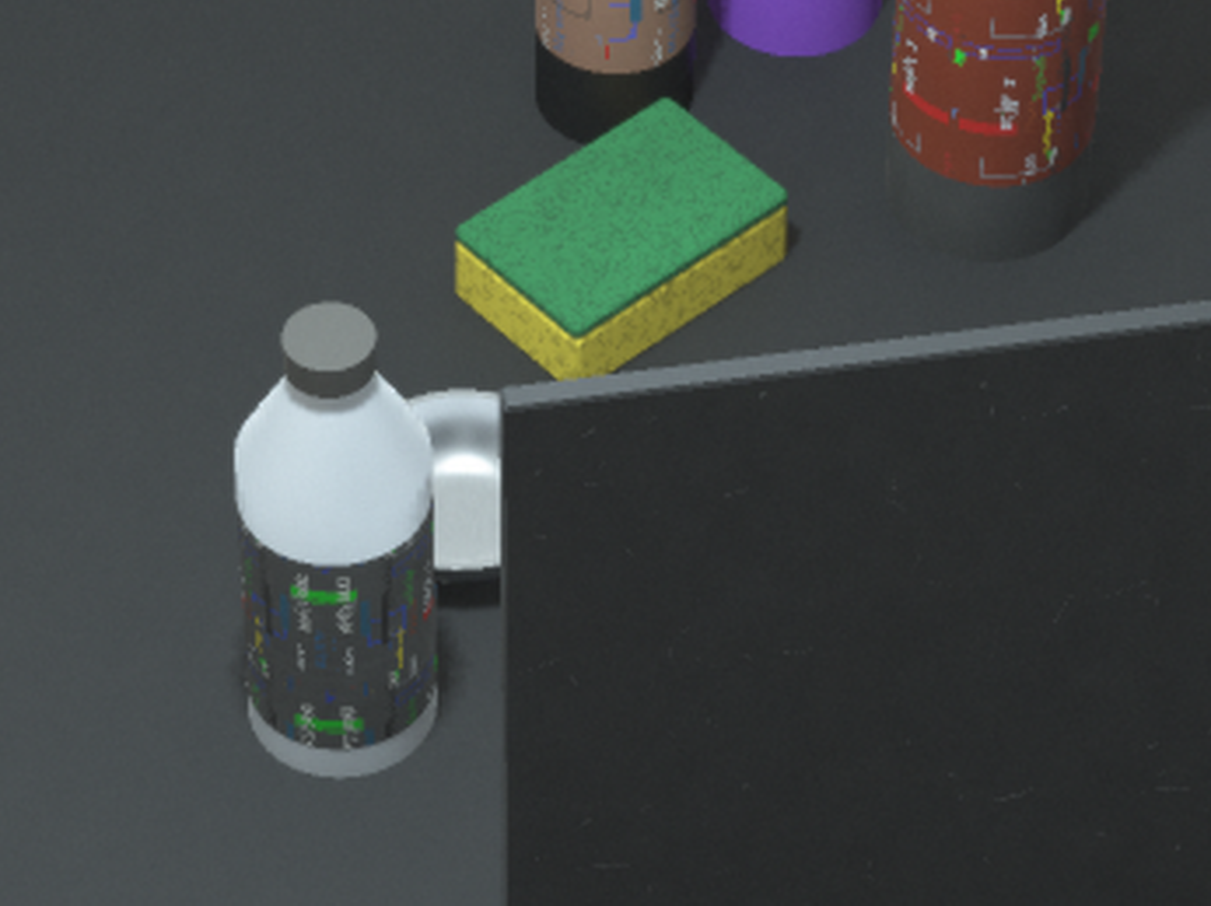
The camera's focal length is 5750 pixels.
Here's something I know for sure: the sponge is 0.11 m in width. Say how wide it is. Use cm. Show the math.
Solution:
Actual span = 11.0 cm, as given
Answer: 11.0 cm
